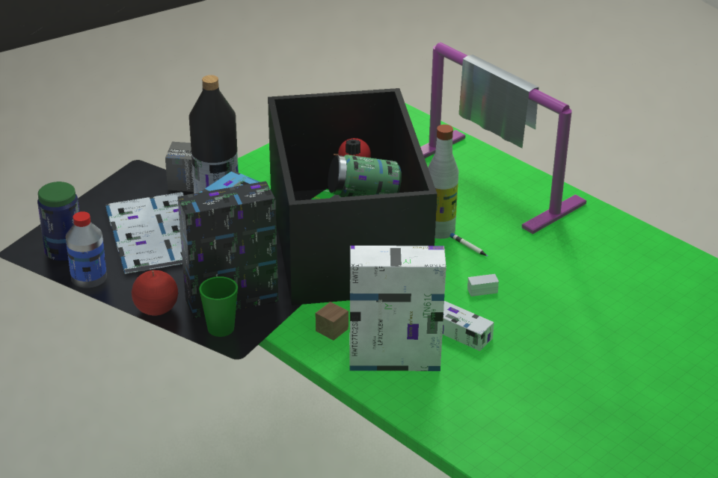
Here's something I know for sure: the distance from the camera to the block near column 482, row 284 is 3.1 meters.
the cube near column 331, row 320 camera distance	2.96 meters
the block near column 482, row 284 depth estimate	3.1 meters
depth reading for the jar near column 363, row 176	3.06 meters
